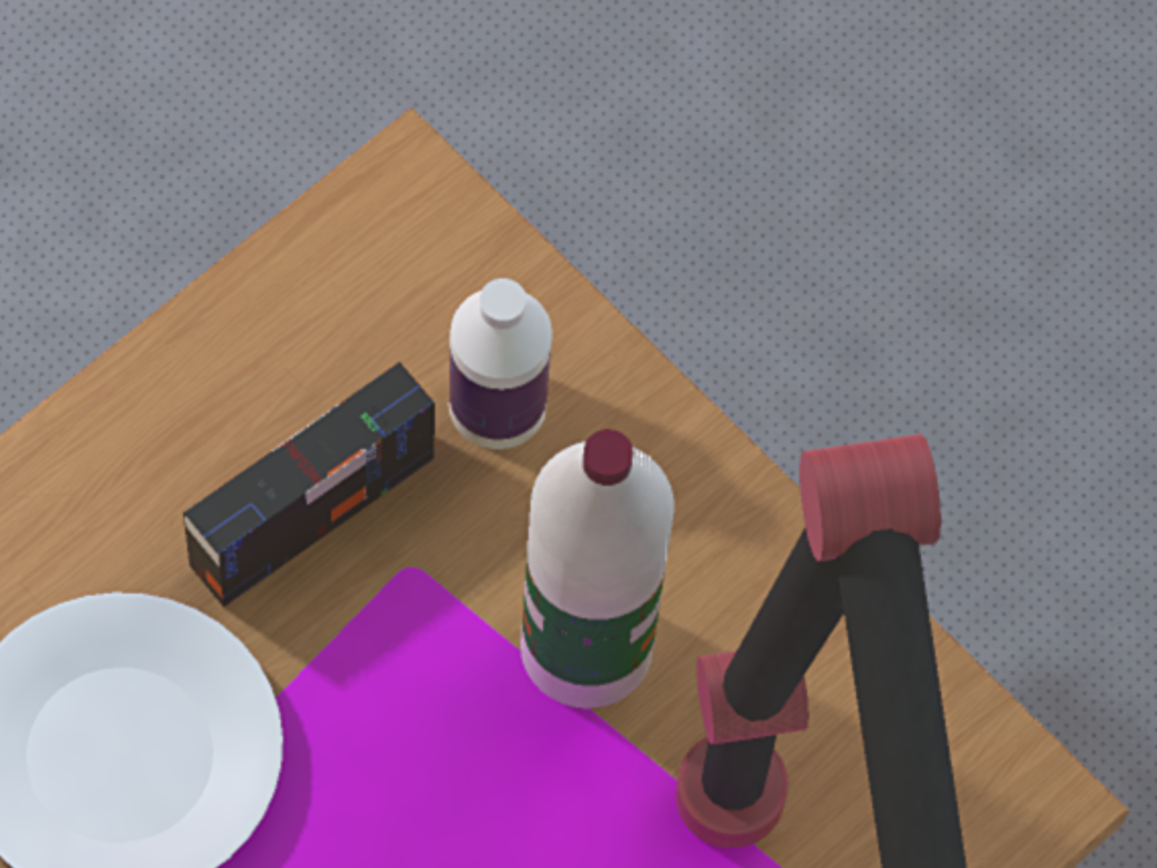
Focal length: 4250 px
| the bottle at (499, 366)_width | 0.06 m |
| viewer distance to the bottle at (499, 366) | 2.77 m |
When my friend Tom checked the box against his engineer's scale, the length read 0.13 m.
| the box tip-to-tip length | 0.13 m |
